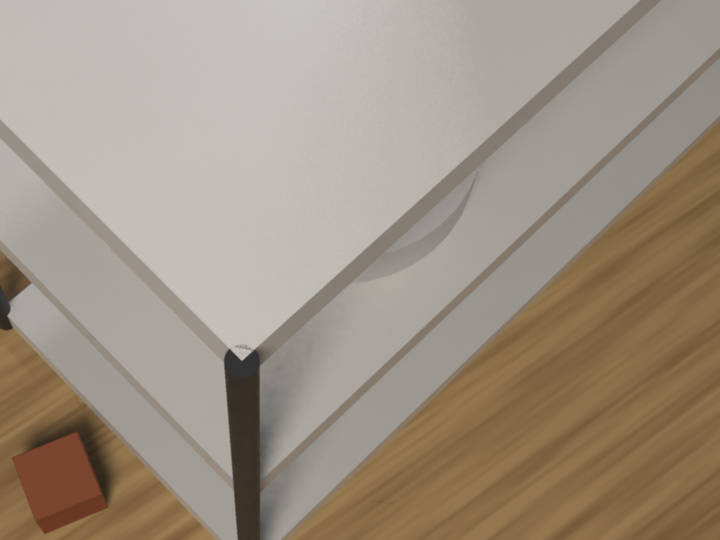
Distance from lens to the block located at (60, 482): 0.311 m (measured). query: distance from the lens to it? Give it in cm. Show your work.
Distance from the camera = 31.1 cm (given)
So the depth is 31.1 cm.
